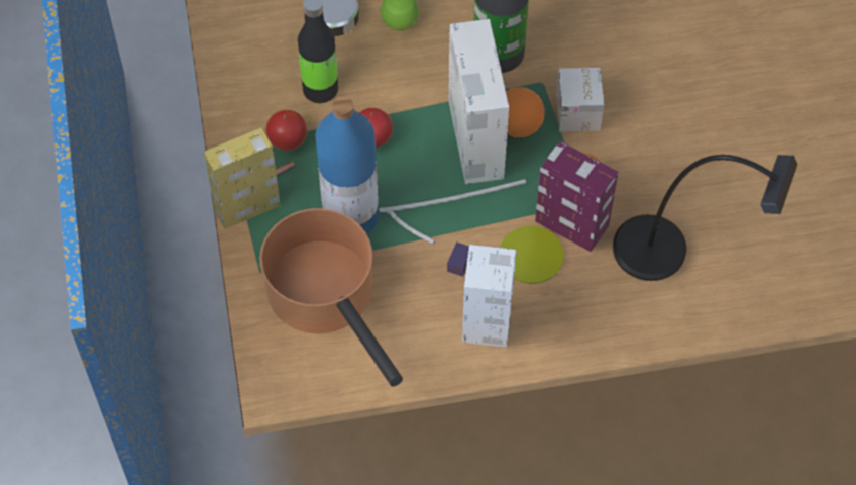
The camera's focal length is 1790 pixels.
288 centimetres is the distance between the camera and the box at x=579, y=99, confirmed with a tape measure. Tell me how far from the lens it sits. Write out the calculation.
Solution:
Distance ≈ 288.0 cm (from the question)
There's nothing to calculate: the depth is 288.0 cm.
